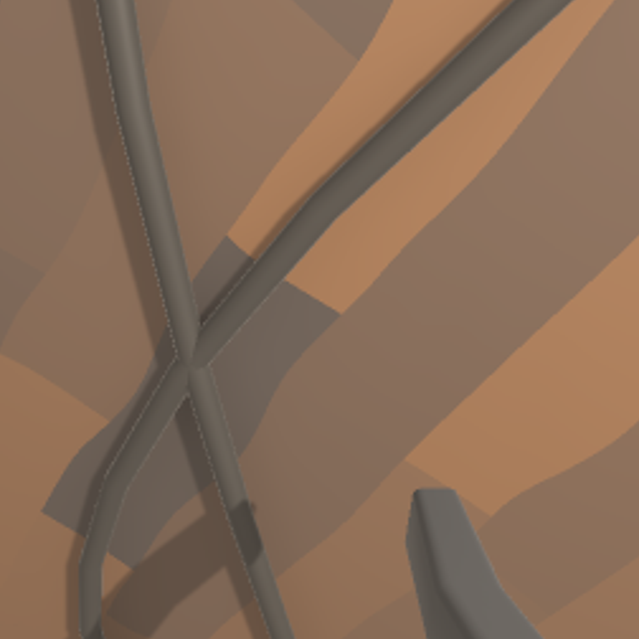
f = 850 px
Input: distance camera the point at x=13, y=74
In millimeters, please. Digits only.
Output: 122
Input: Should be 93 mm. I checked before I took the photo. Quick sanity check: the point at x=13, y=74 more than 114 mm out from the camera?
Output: Nope
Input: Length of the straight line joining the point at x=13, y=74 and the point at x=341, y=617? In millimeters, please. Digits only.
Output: 89
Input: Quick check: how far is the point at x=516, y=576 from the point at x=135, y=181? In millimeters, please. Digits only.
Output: 76
